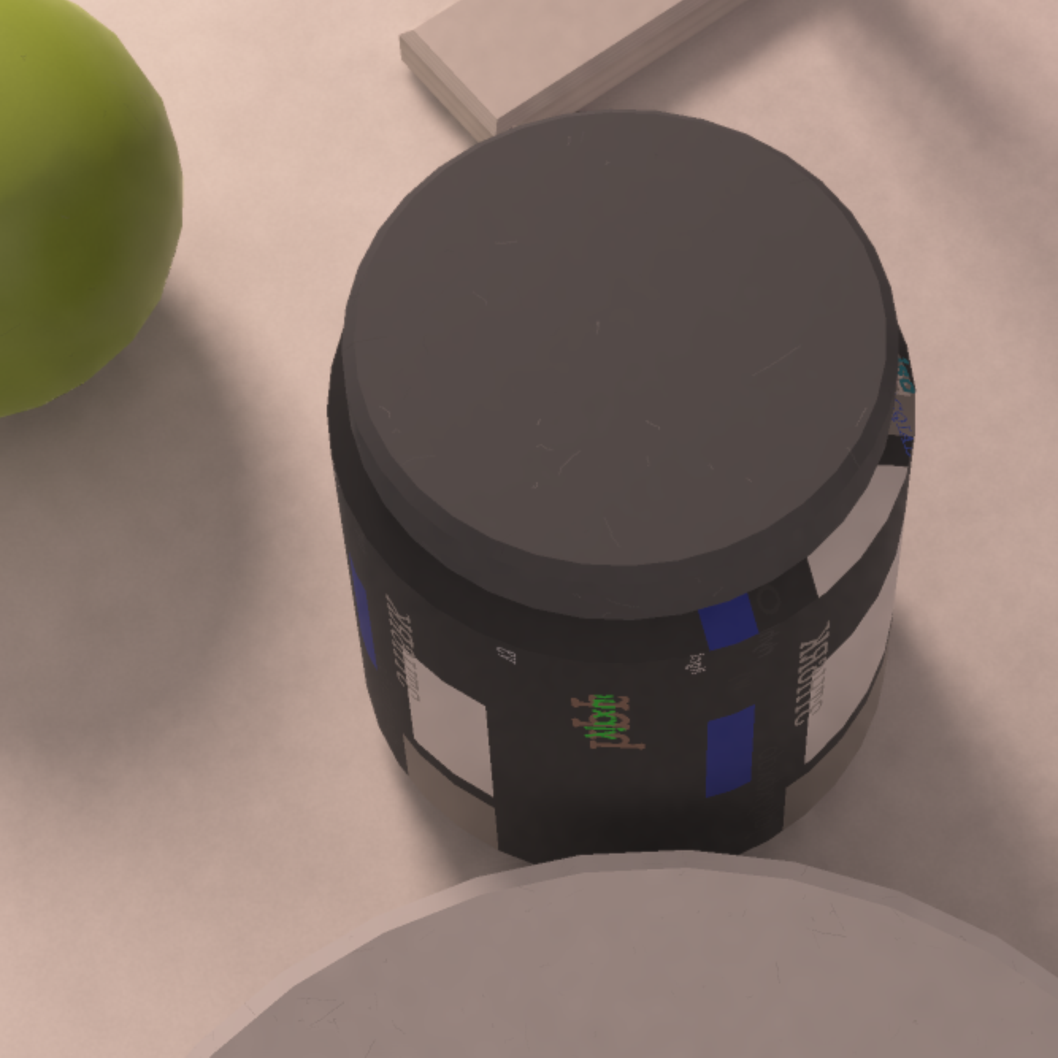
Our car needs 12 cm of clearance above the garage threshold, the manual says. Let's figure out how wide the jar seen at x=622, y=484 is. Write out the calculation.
Distance from the camera ≈ 55.1 cm
Edge pixels: (339, 497), (909, 470)
Size in pixels = √((909 - 339)² + (497 - 470)²) = 571 px
Focal length ≈ 3670 px
Actual size = distance from the camera × size in pixels / focal length = 55.1 × 571 / 3670 = 8.6 cm
